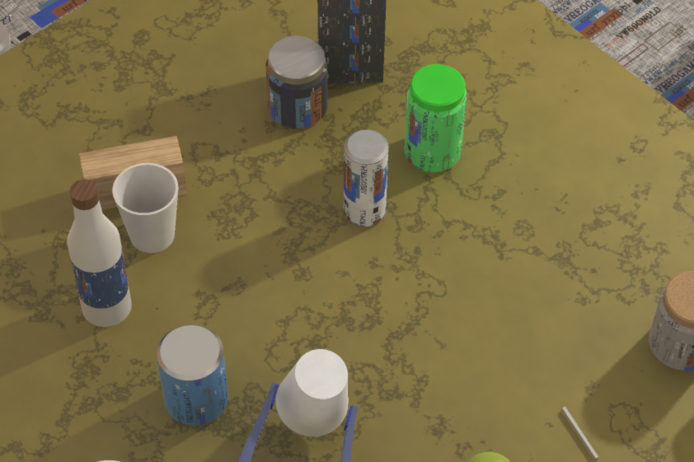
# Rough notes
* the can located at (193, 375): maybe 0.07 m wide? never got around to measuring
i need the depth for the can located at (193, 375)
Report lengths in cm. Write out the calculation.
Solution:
Physical size ≈ 7.1 cm
Edges: (161, 378), (225, 371)
Size in the image = √((225 − 161)² + (378 − 371)²) = 64 px
Focal length ≈ 1700 px
Depth = focal length × physical size ÷ size in the image = 1700 × 7.1 ÷ 64 = 188.6 cm
